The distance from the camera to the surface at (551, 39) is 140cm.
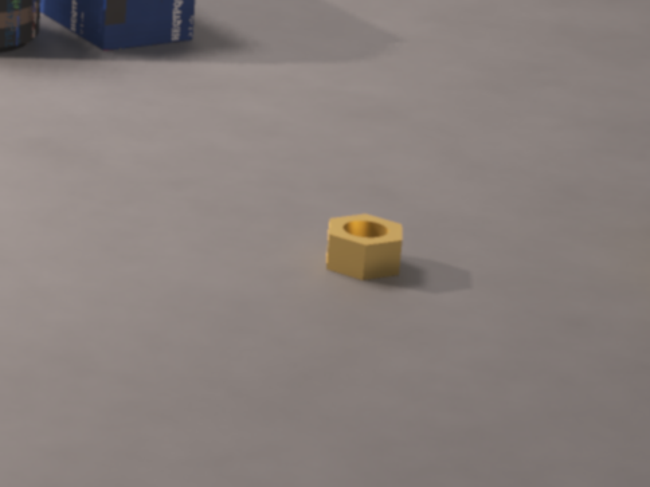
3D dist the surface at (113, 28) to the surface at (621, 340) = 40cm
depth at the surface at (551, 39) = 140cm
